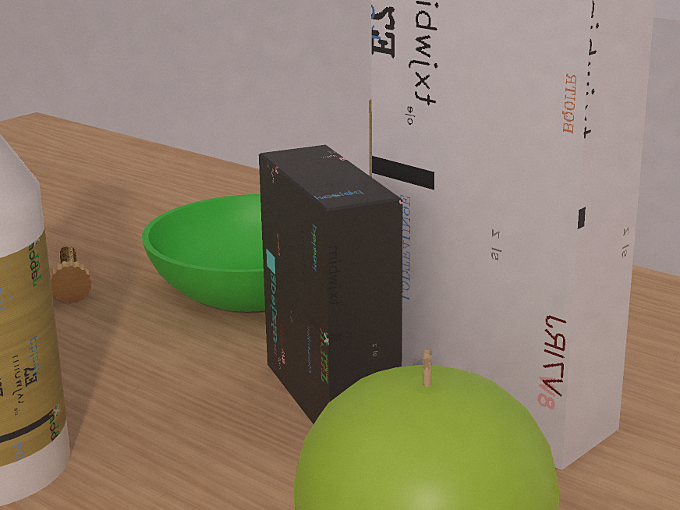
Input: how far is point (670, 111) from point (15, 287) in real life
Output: approximately 3249 millimeters
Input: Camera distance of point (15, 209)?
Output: approximately 373 millimeters
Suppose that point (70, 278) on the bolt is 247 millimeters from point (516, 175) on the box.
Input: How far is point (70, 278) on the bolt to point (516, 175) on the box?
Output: 247 millimeters
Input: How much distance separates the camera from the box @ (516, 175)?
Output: approximately 390 millimeters
